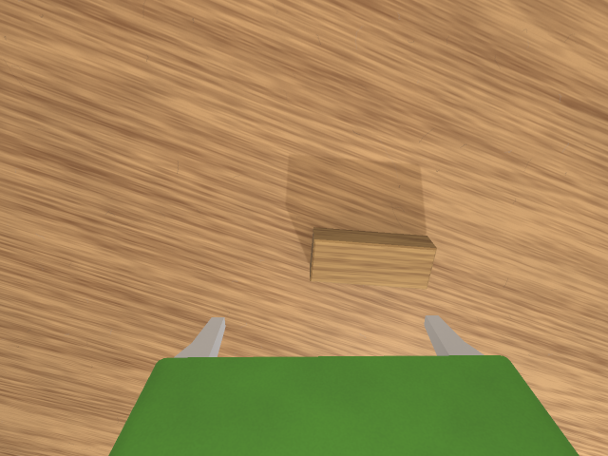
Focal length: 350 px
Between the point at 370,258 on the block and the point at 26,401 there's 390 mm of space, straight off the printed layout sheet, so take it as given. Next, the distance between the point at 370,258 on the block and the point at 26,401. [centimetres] From what you told me, 39 cm.
